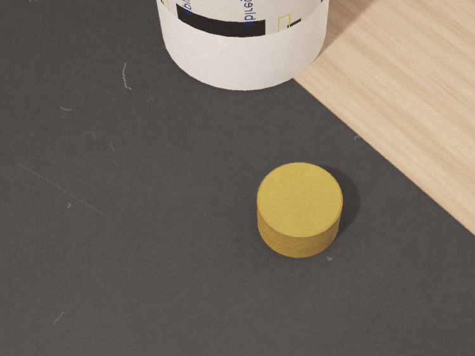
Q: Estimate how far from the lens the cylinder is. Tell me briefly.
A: It's 0.319 m away.
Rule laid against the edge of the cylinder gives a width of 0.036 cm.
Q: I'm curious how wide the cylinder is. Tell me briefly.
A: 0.036 cm can't be right. It looks like about 0.036 m.
